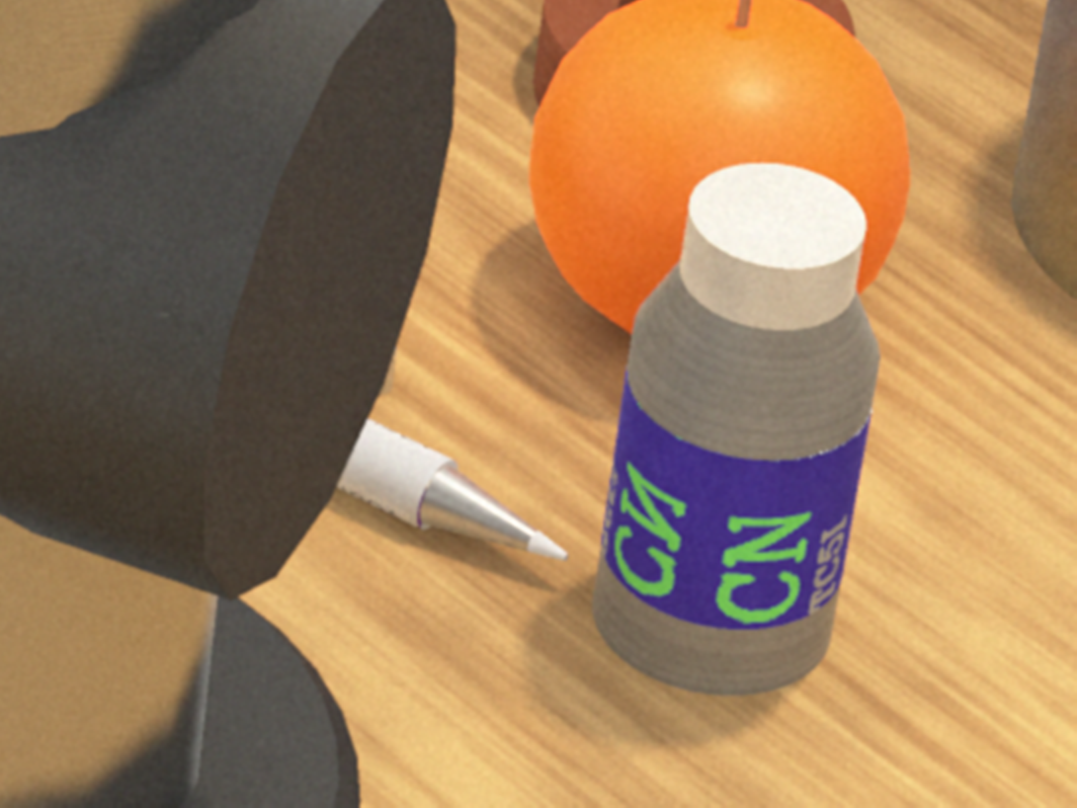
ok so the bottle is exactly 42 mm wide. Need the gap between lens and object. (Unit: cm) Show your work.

True span ≈ 4.2 cm (your figure)
Opposite edges: (621, 409), (863, 449)
Apparent span = √((863 - 621)² + (449 - 409)²) = 245 px
Focal length ≈ 6640 px
Distance from the camera = focal length × true span / apparent span = 6640 × 4.2 / 245 = 113.8 cm
